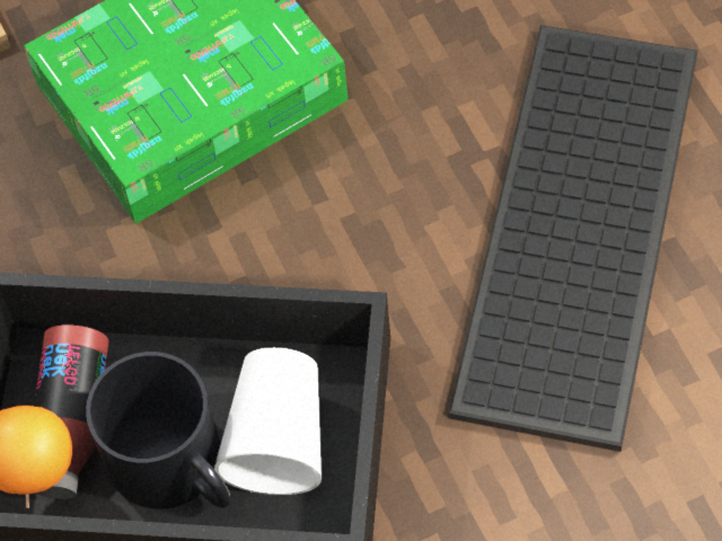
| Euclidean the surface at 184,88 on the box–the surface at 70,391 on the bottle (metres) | 0.3 |
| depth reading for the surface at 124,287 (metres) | 1.5 |
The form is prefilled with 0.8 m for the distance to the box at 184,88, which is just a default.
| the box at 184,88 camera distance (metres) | 1.6 |
